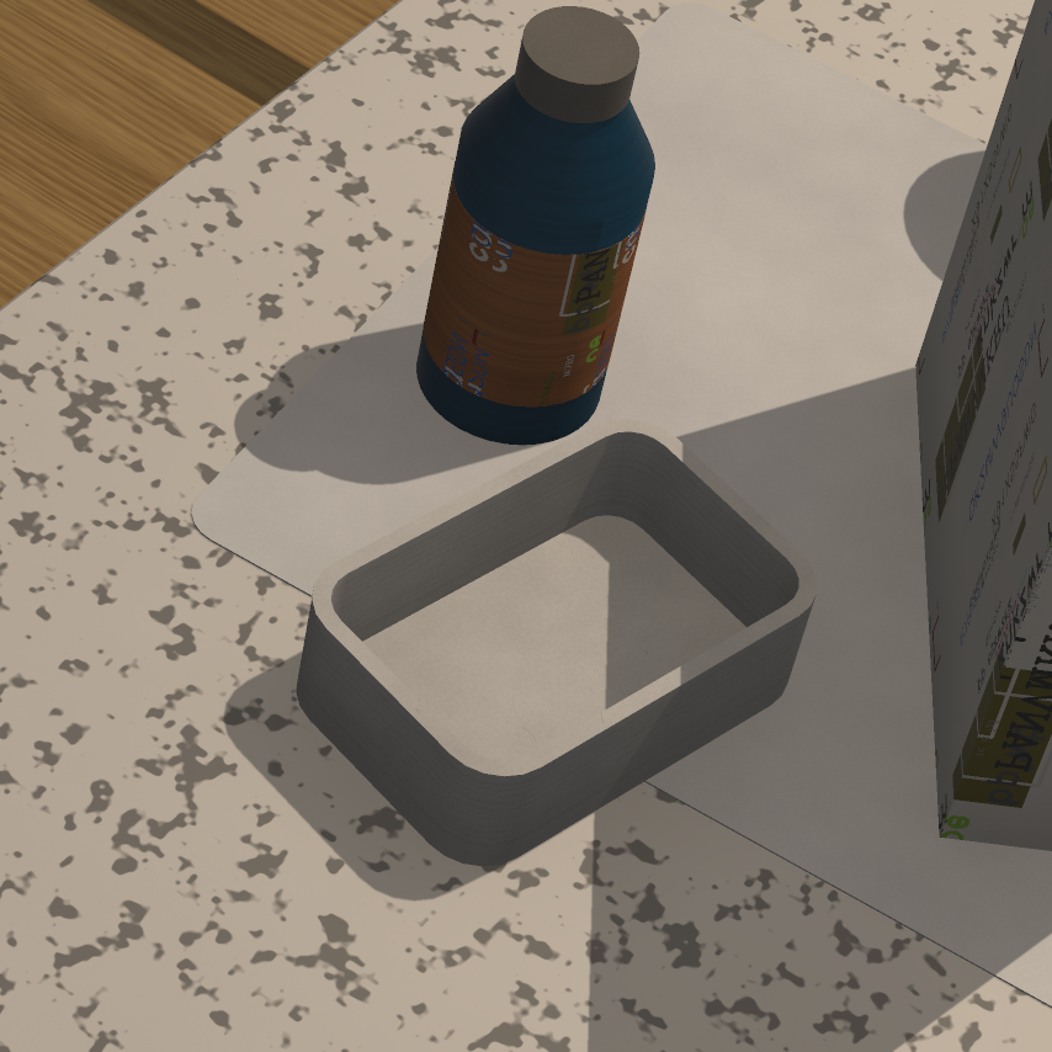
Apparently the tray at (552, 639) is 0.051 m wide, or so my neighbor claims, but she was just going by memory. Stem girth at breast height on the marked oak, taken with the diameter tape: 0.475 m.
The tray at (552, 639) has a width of 0.086 m.
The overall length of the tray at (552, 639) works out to 0.124 m.
